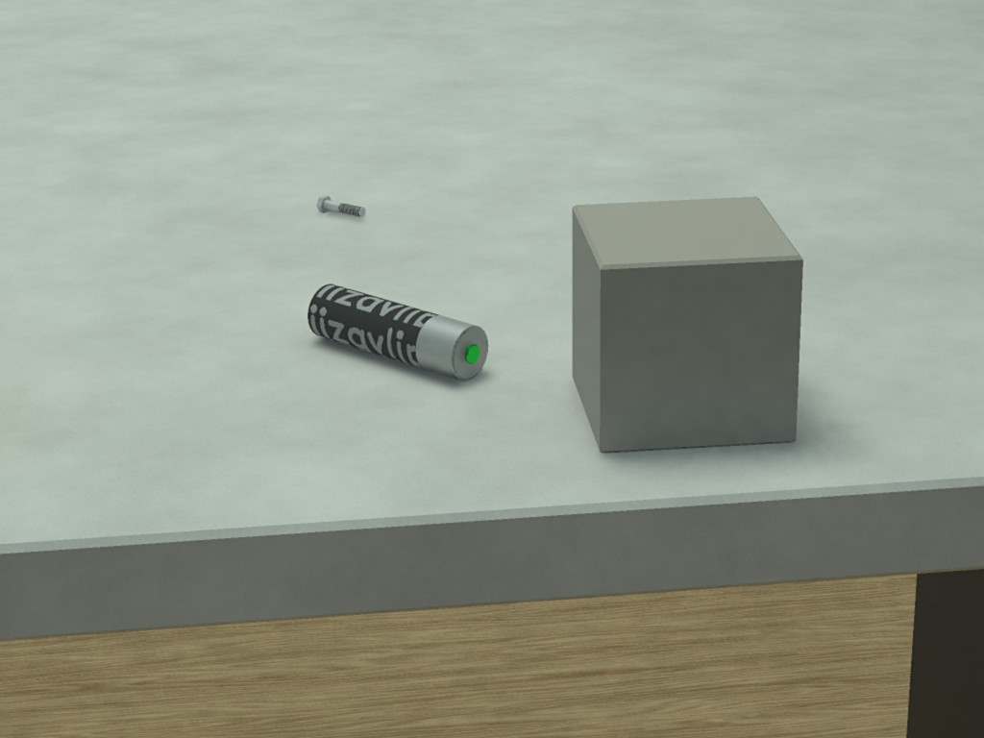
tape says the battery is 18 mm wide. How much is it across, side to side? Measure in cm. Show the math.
Real span = 1.8 cm (given)
So the width is 1.8 cm.
